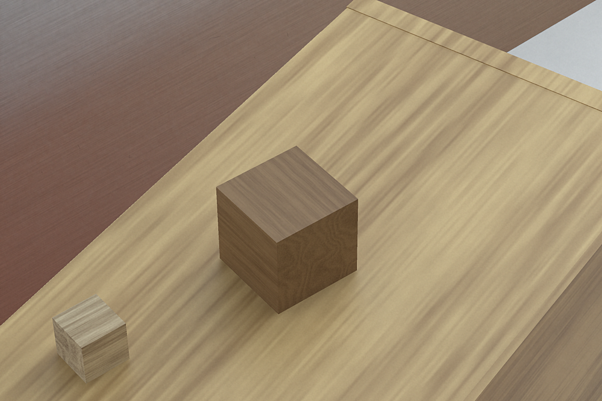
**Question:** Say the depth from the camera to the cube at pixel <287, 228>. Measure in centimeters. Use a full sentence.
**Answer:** The depth of the cube at pixel <287, 228> is 81.1 cm.

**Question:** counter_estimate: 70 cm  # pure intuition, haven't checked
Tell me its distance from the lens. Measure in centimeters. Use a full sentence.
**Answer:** Relative to the camera, the cube at pixel <287, 228> sits at a depth of 81.1 cm.

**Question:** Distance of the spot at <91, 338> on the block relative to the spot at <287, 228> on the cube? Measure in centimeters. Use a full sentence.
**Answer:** Between the spot at <287, 228> on the cube and the spot at <91, 338> on the block, the distance is 9.6 cm.

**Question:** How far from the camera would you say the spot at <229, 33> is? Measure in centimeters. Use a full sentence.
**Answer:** In camera coordinates, the spot at <229, 33> has a depth of 144.2 cm.

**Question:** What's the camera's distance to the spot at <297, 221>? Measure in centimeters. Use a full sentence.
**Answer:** The camera is separated from the spot at <297, 221> by 81.5 cm.

